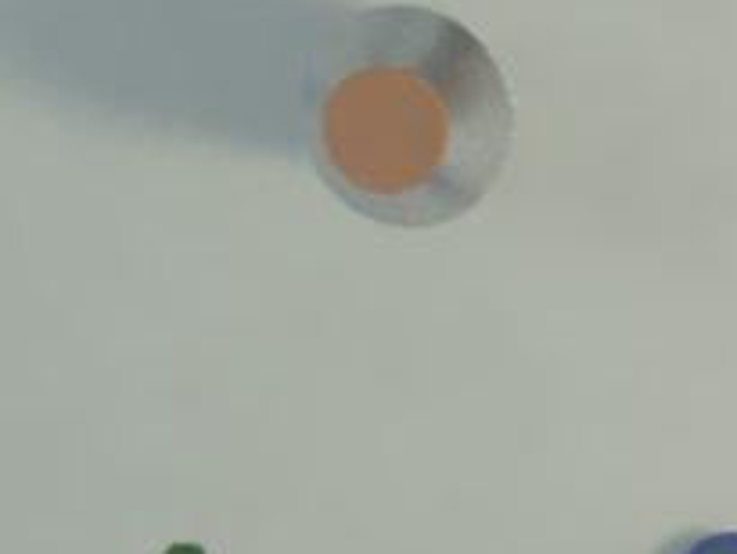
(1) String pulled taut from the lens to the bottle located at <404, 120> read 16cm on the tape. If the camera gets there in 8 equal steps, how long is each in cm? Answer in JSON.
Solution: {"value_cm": 2}
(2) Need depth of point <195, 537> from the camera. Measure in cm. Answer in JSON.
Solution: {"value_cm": 32.3}
